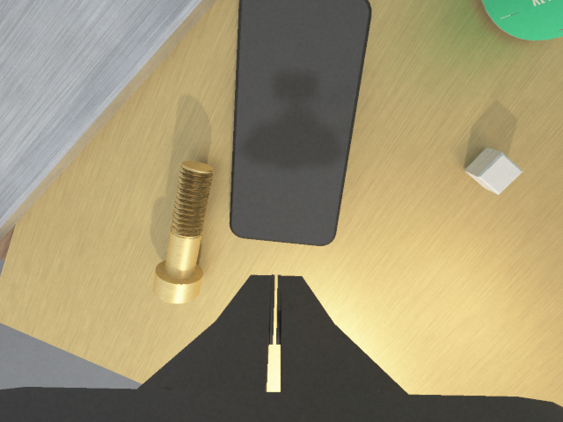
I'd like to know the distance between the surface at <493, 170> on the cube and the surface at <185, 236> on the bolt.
18.5 cm
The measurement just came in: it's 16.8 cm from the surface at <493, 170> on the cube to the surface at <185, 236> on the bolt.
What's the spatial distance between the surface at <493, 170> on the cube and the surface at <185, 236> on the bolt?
16.8 cm
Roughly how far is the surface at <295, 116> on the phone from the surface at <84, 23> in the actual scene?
11.7 cm
